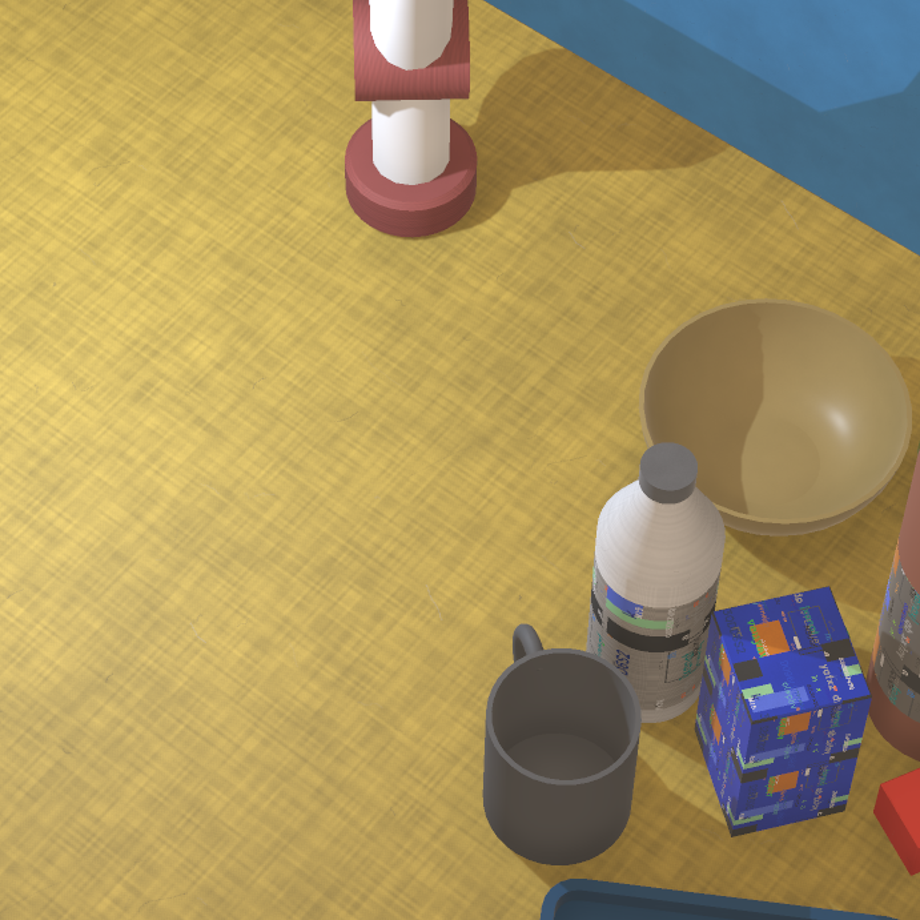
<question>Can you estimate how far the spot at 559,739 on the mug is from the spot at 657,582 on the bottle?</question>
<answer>0.5 feet</answer>
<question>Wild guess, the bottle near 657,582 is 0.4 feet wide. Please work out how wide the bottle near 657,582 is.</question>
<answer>0.2 feet</answer>
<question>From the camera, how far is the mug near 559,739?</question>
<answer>5.8 feet</answer>
